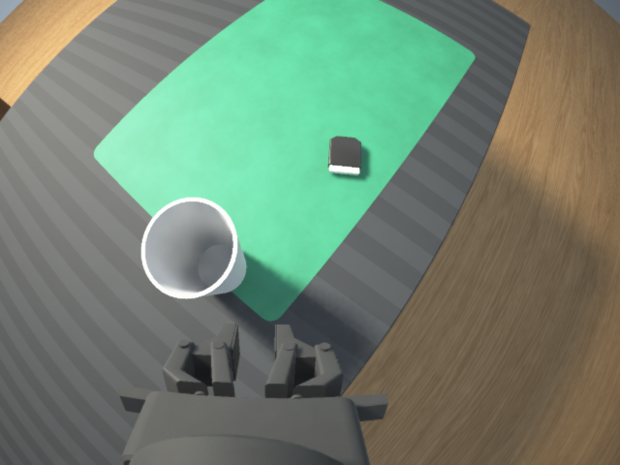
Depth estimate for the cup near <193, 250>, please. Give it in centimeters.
approximately 31.3 centimeters
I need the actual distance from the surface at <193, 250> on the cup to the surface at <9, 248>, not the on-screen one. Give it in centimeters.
approximately 33.2 centimeters
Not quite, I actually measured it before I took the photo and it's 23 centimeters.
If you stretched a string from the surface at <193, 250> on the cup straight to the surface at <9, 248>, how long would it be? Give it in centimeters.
23 centimeters
